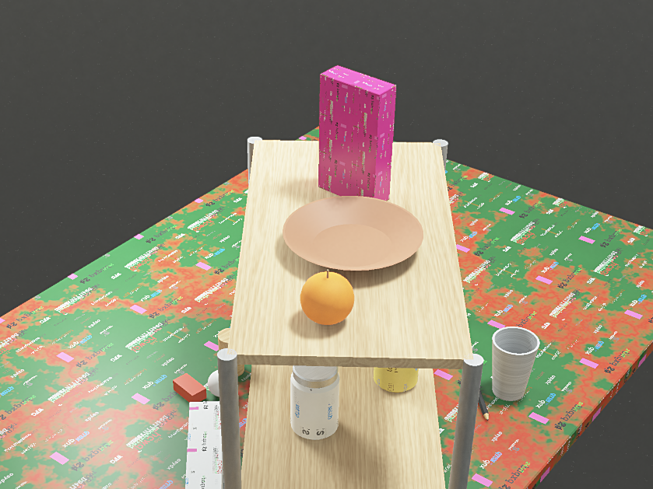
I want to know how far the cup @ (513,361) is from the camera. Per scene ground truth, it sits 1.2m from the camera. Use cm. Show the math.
Depth ≈ 120.0 cm (your figure)
So the depth is 120.0 cm.
